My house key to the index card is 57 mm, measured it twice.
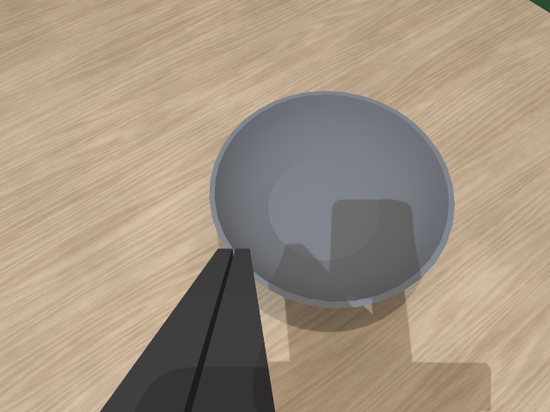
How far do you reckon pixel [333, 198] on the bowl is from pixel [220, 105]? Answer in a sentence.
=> It comes to 118 mm.
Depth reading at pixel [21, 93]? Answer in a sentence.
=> That's 266 mm.
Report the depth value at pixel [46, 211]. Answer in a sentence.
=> It's roughly 220 mm from the lens.
